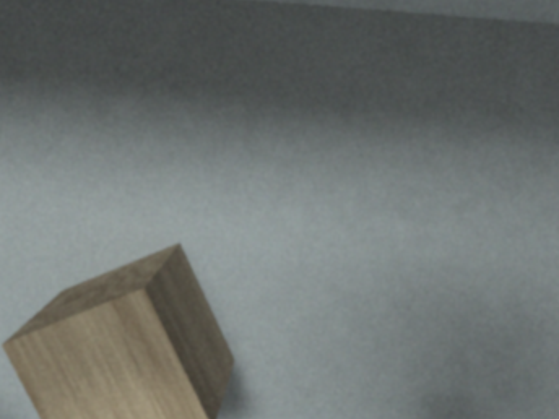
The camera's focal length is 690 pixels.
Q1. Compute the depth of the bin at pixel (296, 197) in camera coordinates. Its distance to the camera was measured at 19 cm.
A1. 19 cm.

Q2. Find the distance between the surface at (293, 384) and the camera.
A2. 20.3 cm.

